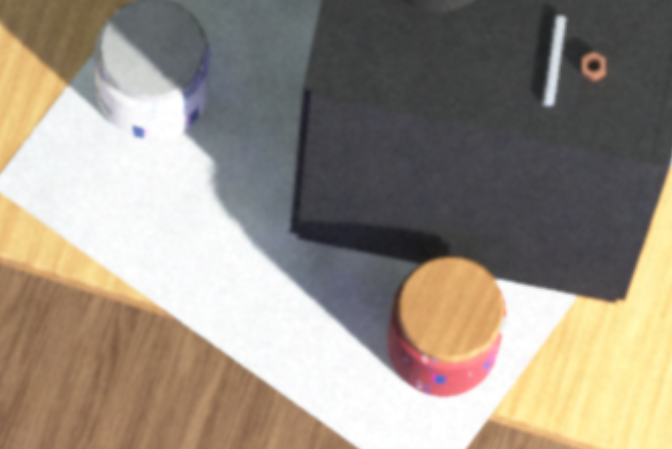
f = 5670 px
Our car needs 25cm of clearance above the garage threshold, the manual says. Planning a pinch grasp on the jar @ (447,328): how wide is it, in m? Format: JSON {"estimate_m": 0.08}
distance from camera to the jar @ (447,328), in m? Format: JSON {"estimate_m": 4.18}
